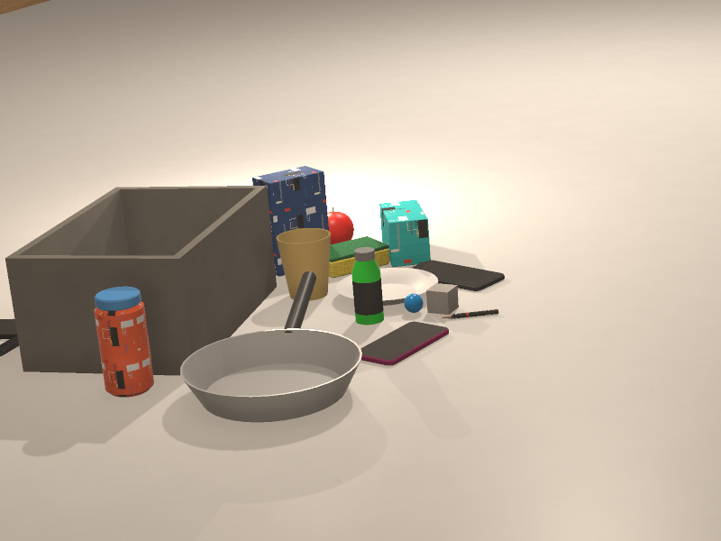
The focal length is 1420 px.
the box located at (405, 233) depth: 2.34 m
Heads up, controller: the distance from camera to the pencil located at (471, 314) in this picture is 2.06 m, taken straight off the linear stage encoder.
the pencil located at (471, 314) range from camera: 2.06 m
